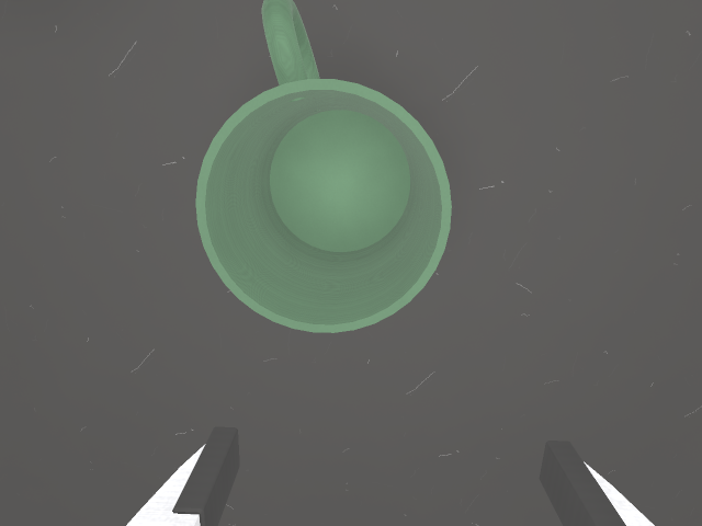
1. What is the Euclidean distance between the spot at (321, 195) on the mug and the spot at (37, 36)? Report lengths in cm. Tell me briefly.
My estimate is 16.3 cm.
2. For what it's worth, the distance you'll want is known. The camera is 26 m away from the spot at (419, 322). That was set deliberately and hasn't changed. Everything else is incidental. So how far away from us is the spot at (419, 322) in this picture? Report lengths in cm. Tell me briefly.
I think there's been a mix-up: it looks like 25.8 cm, not 26 m.
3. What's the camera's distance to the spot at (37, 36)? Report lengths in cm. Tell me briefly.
Somewhere near 22.2 cm.
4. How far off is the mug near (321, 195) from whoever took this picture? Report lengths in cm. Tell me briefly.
Depth: 23.5 cm.
